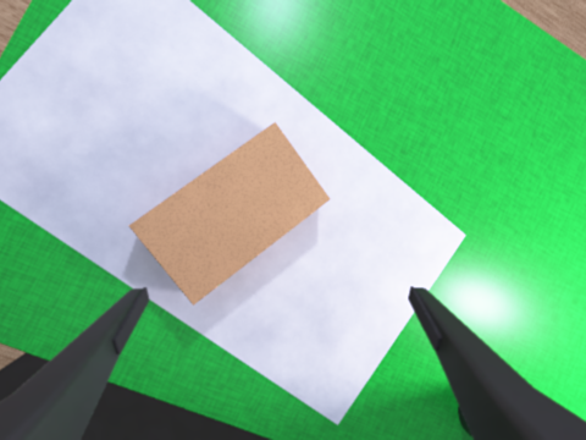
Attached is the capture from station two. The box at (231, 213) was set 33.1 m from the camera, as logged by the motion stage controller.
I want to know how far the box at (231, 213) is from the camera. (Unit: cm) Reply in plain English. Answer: That 33.1 m doesn't fit this picture. I'd estimate 33.1 cm.
